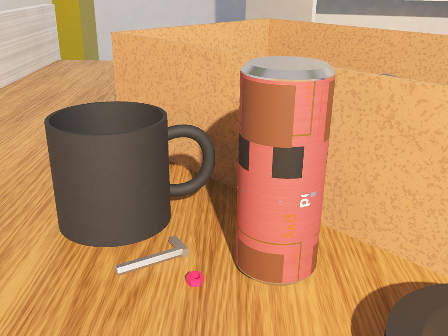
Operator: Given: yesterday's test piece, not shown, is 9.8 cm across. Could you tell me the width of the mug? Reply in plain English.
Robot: Maybe 12 cm.
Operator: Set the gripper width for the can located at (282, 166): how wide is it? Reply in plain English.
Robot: Looks like 5.1 cm.
